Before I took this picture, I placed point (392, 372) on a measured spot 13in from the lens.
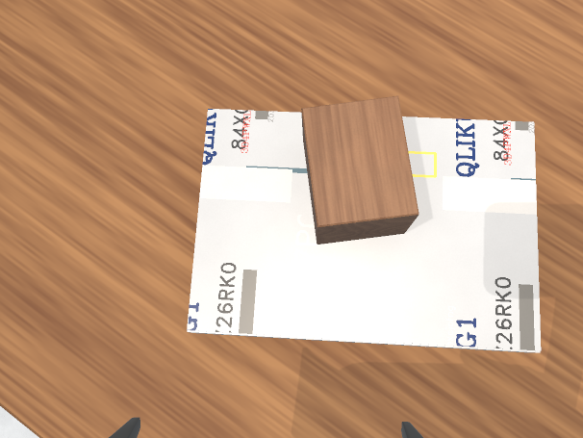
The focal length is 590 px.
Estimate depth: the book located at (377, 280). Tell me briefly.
The camera sees the book located at (377, 280) at a depth of 12.6in.
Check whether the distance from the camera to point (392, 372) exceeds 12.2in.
yes
